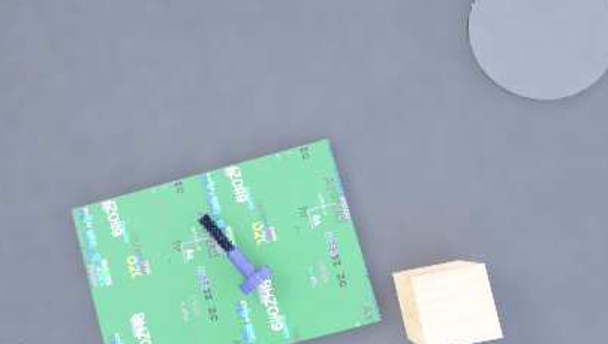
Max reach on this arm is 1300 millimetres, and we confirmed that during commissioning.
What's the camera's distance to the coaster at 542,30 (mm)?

~458 millimetres.

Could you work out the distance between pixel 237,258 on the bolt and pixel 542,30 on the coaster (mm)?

~267 millimetres.

